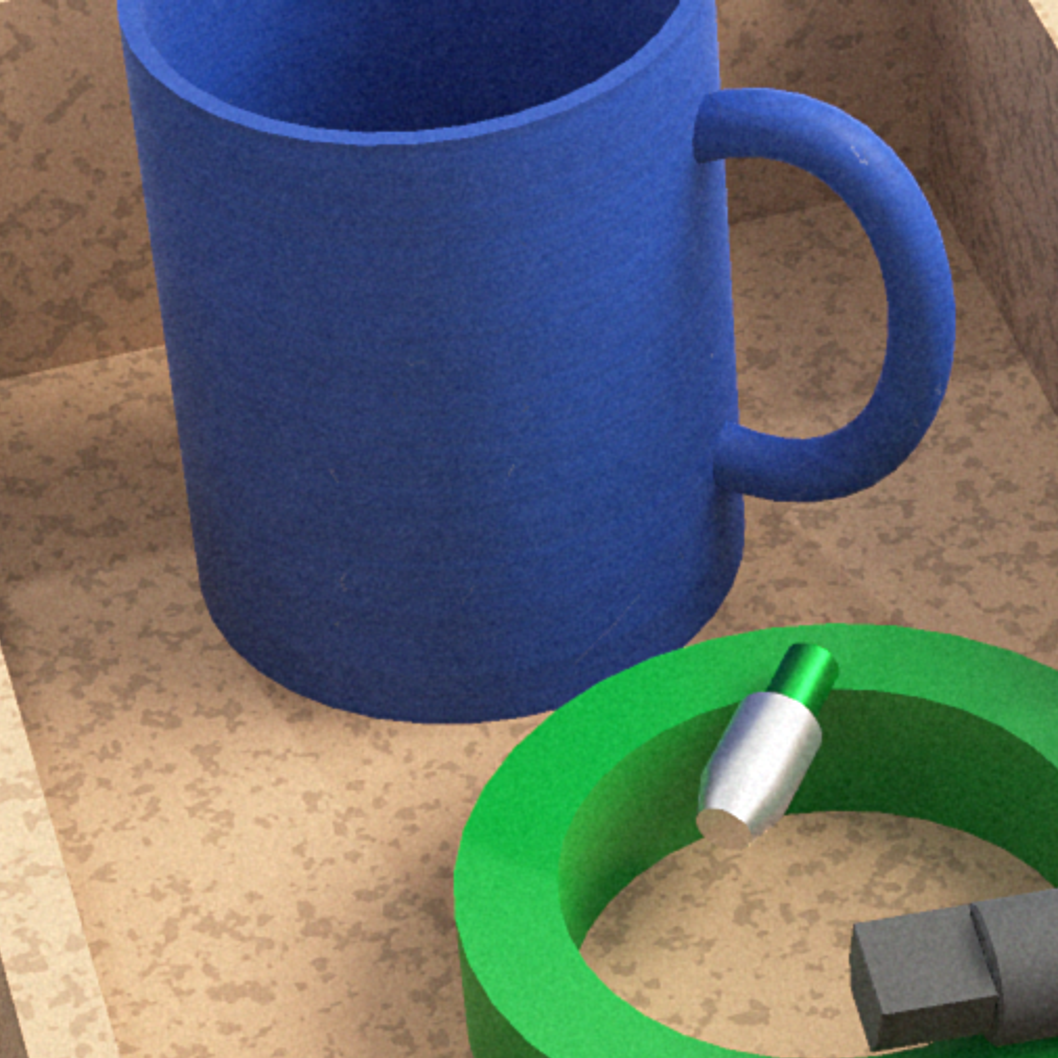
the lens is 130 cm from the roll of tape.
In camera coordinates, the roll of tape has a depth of 130 cm.
